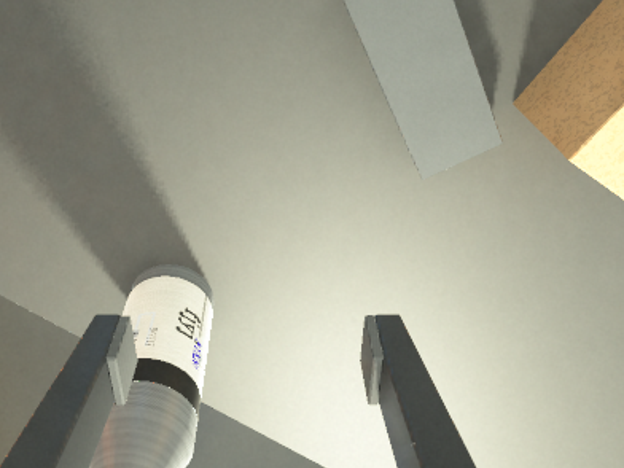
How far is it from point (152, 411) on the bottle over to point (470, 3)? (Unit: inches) Around 11.1 in.
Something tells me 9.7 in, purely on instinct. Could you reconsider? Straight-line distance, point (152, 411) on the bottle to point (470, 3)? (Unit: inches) Around 11.1 in.
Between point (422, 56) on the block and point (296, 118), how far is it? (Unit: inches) Around 3.3 in.
